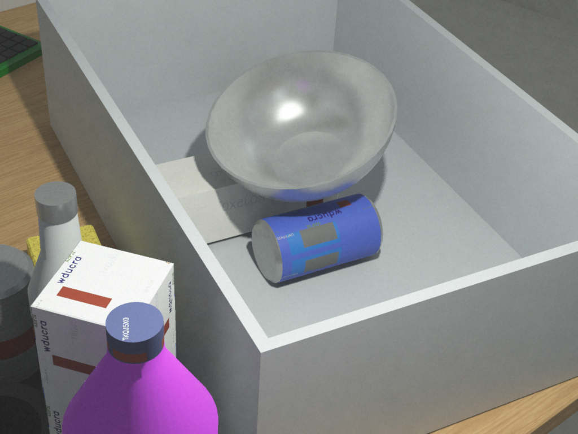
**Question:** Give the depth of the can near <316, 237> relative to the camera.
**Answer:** approx. 964 mm

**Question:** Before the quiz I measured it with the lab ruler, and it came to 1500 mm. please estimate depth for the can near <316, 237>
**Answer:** 1500 mm

